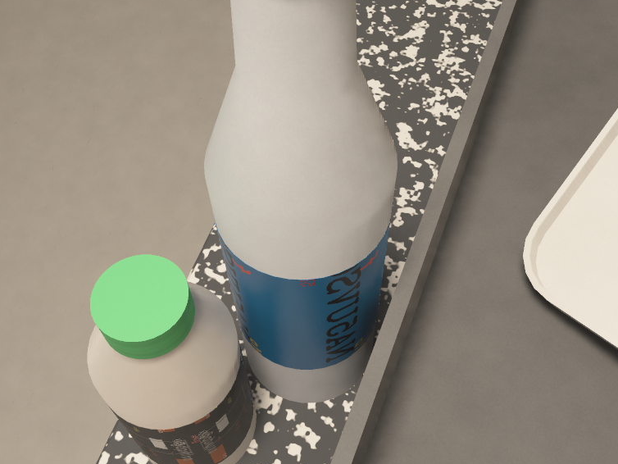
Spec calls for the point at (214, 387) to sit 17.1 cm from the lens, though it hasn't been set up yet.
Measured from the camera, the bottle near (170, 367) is 22.5 cm away.
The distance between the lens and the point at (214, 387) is 23.7 cm.
